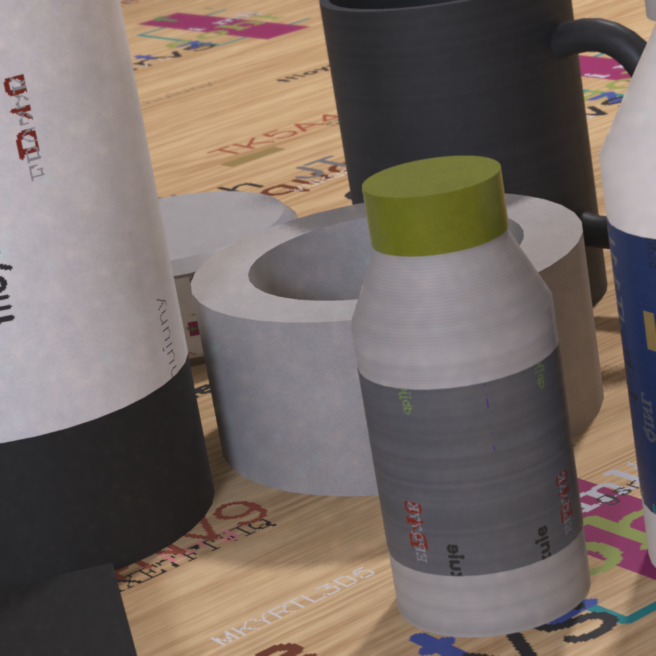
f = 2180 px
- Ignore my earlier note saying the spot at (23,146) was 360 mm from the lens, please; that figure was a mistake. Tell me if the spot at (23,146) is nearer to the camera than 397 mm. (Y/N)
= N.
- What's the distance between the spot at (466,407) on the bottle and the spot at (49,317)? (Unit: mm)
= 114
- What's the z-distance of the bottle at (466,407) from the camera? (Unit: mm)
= 458
